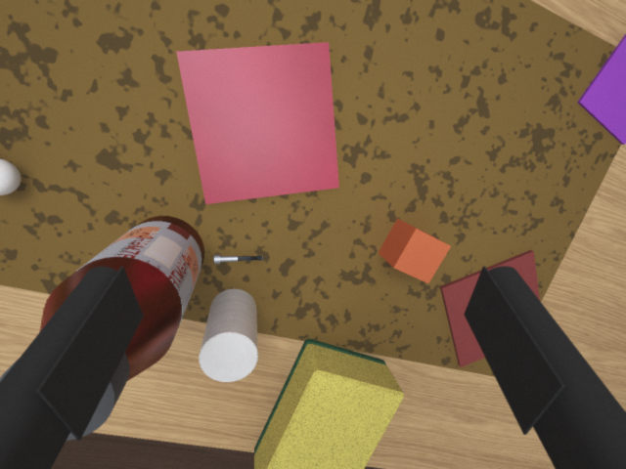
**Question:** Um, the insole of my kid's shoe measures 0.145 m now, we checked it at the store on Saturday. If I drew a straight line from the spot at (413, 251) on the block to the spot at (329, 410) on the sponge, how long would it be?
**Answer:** Estimated: 0.121 m.

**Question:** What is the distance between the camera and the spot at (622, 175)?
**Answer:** Roughly 0.267 m from the viewpoint.

